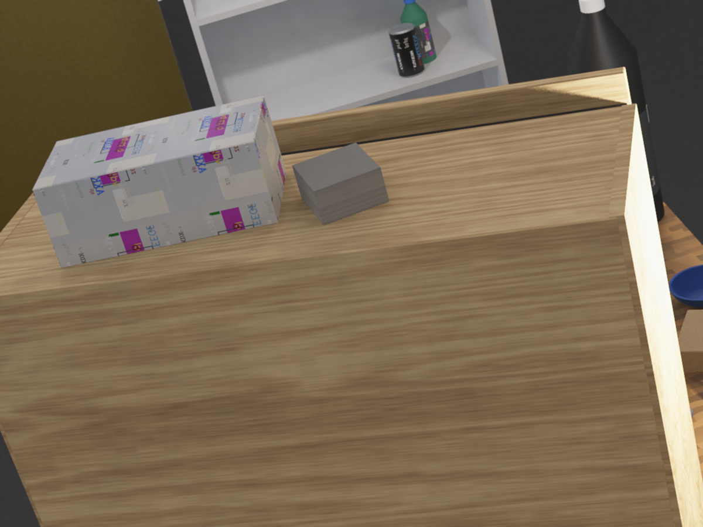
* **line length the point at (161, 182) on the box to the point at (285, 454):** 22.4 cm
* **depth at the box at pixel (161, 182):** 113.1 cm
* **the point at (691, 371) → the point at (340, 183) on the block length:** 72.6 cm
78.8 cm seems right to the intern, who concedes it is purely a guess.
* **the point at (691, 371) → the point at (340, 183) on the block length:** 72.6 cm
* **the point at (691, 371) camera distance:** 170.5 cm
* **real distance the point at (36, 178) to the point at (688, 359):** 255.5 cm
